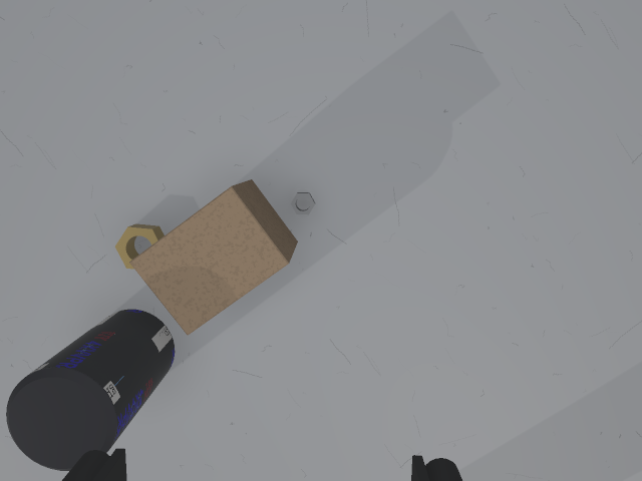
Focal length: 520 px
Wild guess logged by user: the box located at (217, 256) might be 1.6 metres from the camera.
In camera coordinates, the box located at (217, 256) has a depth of 0.33 metres.
